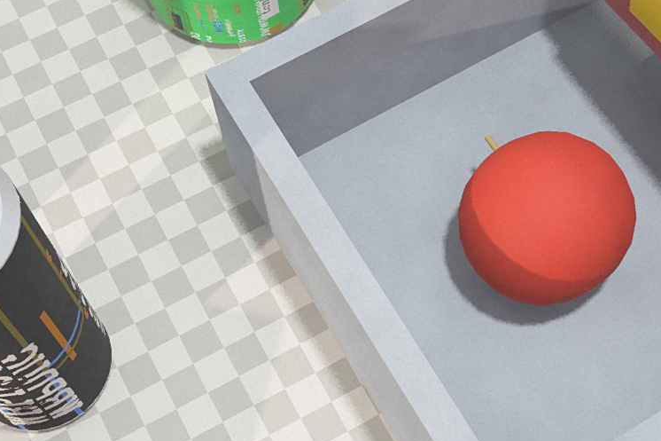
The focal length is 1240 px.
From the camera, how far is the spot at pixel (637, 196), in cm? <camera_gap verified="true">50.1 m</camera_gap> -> That 50.1 m doesn't fit this picture. I'd estimate 50.1 centimetres.
